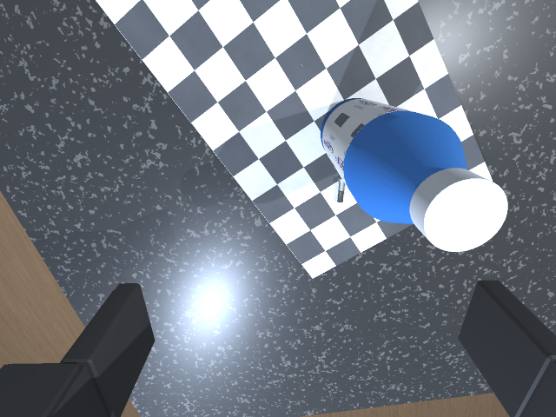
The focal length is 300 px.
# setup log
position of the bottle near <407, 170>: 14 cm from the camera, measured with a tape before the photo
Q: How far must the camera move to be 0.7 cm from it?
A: 13.3 cm
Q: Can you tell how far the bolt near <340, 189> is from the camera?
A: approximately 31.5 cm
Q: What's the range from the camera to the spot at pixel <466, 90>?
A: approximately 28.5 cm
